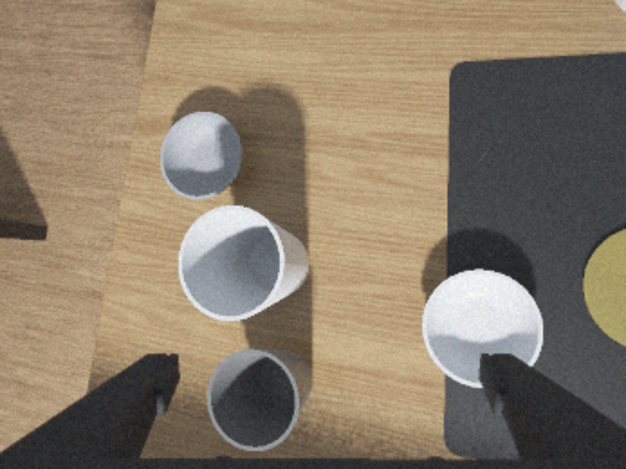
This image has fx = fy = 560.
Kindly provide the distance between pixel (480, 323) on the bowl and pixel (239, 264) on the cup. approx 0.206 meters
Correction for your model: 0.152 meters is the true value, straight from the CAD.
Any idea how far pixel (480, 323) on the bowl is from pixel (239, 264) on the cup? I get 0.152 meters.
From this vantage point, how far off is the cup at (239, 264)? 0.359 meters.
